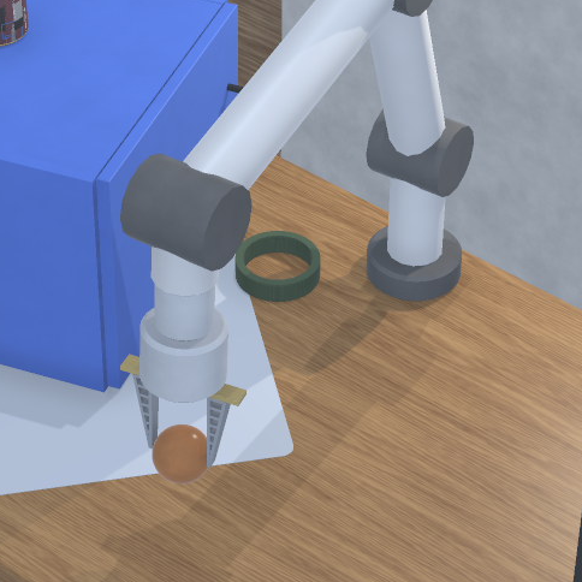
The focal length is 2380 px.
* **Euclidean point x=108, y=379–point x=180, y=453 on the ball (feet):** 0.8
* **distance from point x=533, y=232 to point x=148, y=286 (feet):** 2.2
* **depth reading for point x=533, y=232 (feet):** 9.7
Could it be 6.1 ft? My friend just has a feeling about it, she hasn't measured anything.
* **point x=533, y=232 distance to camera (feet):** 9.7
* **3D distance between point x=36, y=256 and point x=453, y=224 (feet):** 2.7
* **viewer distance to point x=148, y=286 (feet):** 8.1
